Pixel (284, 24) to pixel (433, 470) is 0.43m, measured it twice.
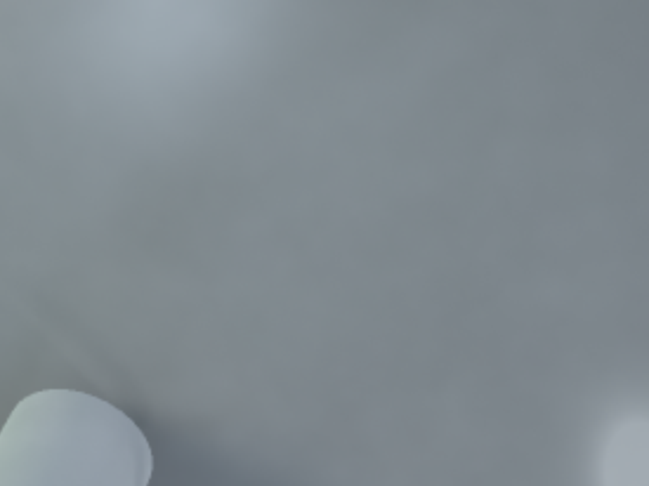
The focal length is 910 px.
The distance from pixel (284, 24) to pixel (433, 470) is 0.43m.
